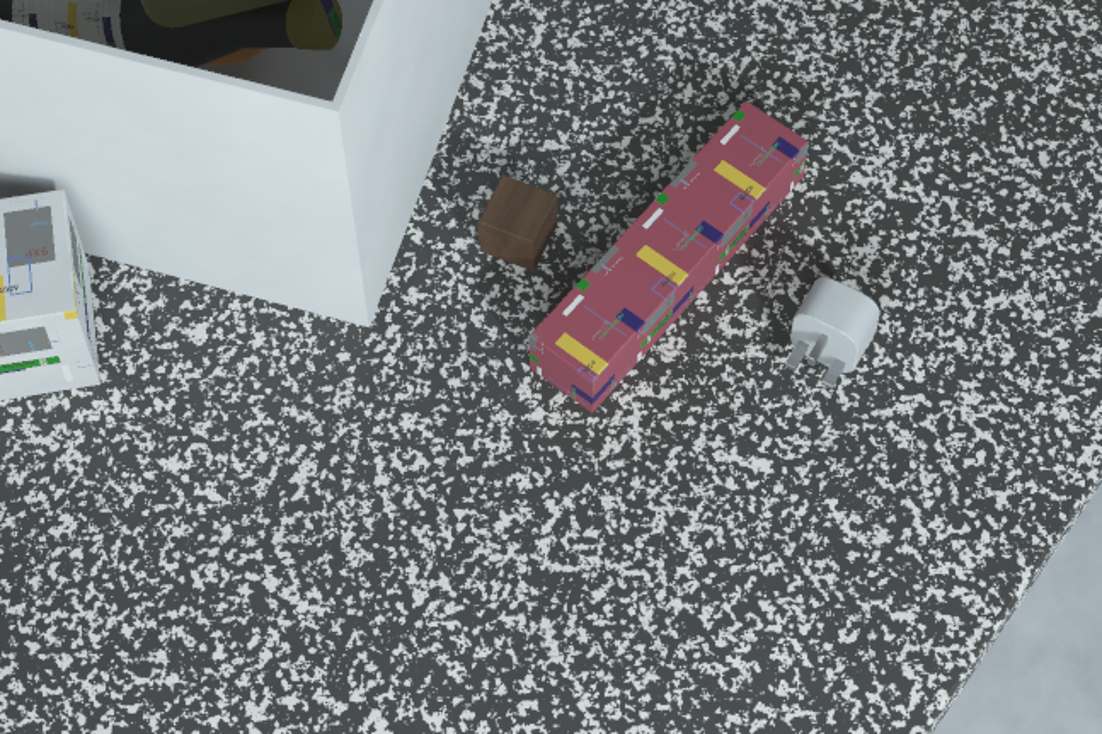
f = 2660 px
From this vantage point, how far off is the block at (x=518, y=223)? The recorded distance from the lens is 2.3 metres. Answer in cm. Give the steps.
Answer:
Depth ≈ 230.0 cm (your figure)
So the depth is 230.0 cm.
